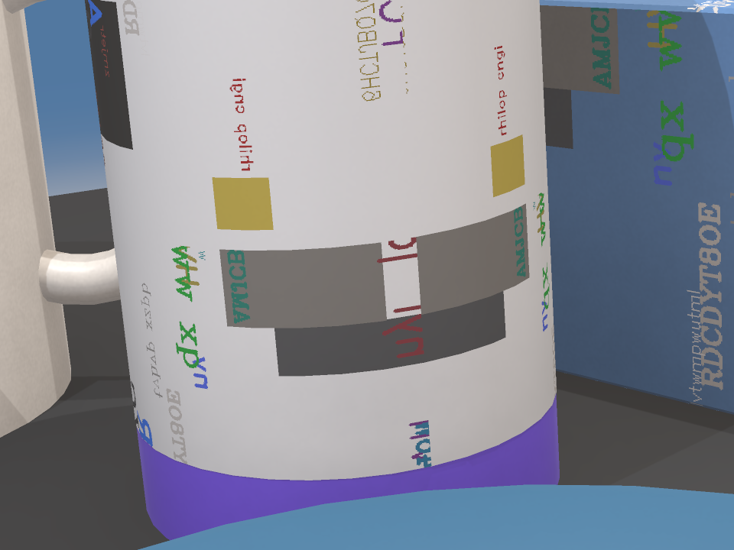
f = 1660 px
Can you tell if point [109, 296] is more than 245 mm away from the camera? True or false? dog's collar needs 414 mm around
True.
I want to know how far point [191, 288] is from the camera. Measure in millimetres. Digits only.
239
